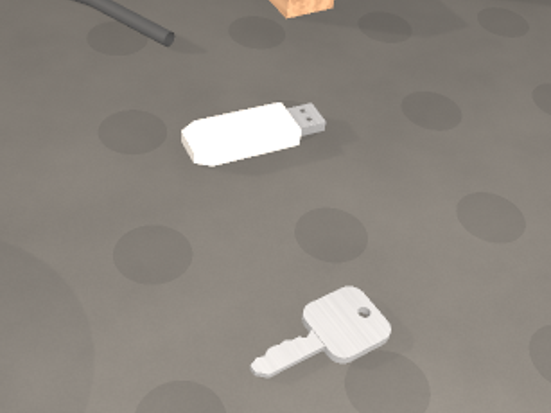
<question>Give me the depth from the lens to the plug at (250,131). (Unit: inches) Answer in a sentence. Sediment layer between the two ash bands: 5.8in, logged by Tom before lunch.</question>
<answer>The distance between the lens and the plug at (250,131) is 10.5in.</answer>
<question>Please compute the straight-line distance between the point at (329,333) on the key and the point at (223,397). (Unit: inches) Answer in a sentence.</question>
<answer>A string stretched from the point at (329,333) on the key to the point at (223,397) would measure 1.5in.</answer>
